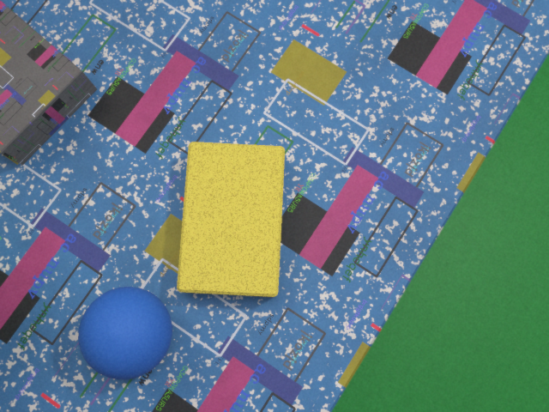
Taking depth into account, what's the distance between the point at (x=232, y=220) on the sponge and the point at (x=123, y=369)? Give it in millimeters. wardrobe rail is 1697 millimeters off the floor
125
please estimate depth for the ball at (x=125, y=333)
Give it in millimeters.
335
